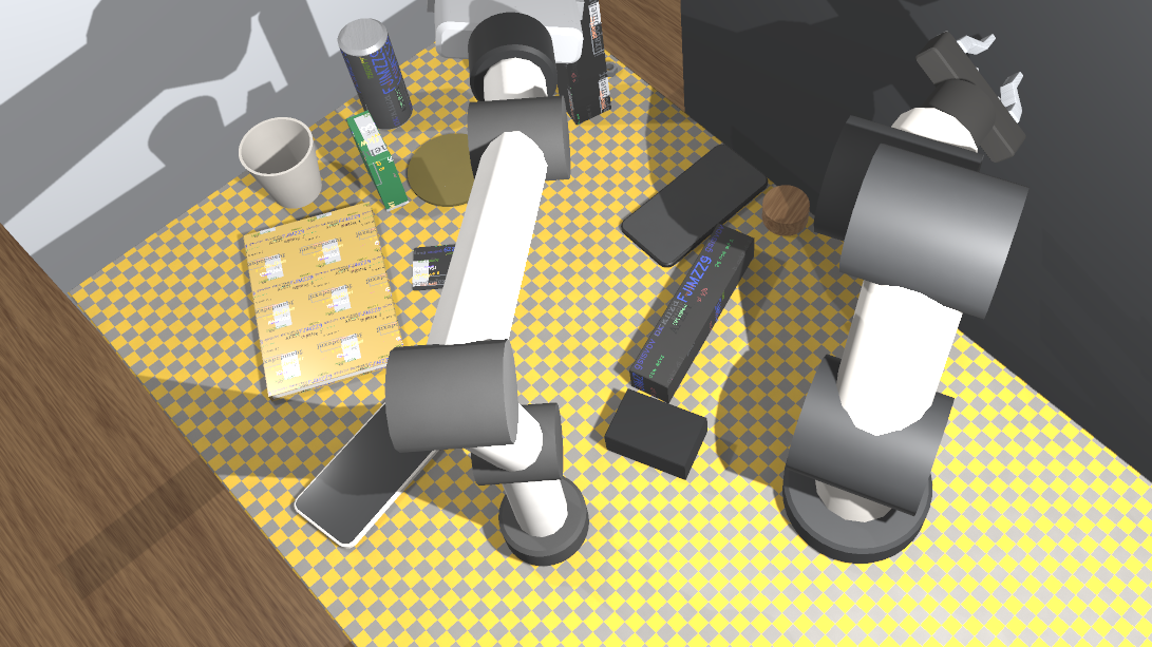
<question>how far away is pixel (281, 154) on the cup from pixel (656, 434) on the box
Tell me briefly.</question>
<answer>Just about 53.9 cm.</answer>
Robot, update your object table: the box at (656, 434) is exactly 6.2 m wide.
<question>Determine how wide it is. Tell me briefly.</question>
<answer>About 6.2 cm, going by the photo. Is 6.2 m a typo?</answer>
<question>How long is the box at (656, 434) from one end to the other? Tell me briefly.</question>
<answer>8.7 cm, roughly.</answer>
